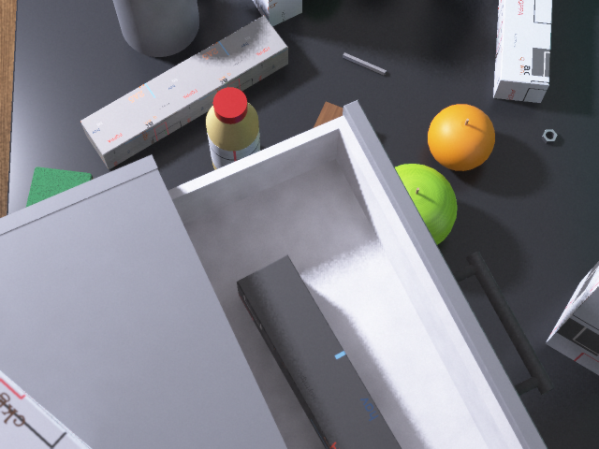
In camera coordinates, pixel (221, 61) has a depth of 106.8 centimeters.
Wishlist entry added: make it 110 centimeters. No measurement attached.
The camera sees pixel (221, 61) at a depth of 106.8 centimeters.
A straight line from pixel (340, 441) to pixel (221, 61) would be 45.7 centimeters long.
